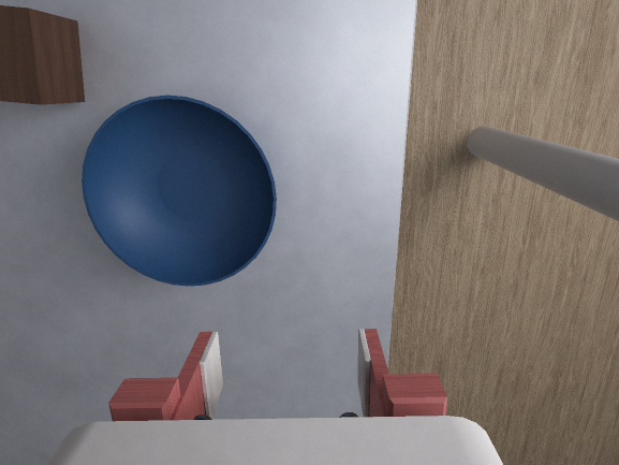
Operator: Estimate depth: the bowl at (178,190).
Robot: 44.4 cm
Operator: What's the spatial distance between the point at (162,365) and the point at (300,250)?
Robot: 23.3 cm
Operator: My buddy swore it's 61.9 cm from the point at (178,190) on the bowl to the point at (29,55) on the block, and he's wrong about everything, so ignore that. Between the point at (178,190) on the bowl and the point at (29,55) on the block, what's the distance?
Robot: 16.7 cm
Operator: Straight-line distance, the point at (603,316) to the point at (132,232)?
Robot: 159.3 cm
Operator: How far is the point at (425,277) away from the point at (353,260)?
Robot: 102.2 cm
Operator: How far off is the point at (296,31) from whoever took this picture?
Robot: 39.4 cm
